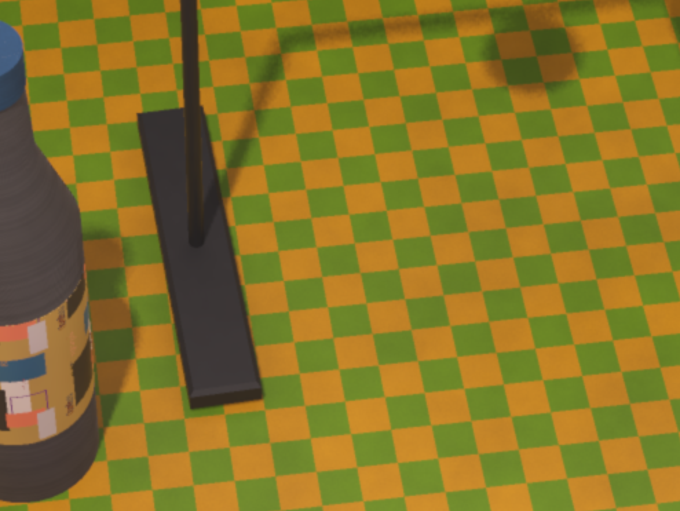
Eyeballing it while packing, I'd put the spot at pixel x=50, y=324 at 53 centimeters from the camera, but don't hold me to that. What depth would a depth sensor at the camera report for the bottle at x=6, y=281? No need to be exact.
Roughly 98 centimeters
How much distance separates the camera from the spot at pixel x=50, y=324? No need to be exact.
Roughly 100 centimeters
